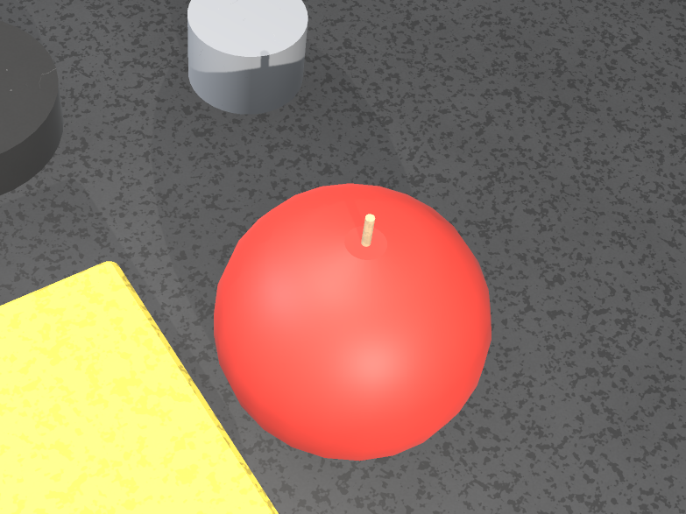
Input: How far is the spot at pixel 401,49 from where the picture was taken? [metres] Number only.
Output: 0.461
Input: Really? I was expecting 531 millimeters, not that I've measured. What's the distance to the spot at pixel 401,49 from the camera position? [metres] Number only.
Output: 0.461
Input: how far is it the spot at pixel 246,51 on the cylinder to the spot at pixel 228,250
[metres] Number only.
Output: 0.07
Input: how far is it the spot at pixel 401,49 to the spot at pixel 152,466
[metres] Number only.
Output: 0.212
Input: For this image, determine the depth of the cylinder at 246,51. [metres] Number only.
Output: 0.413
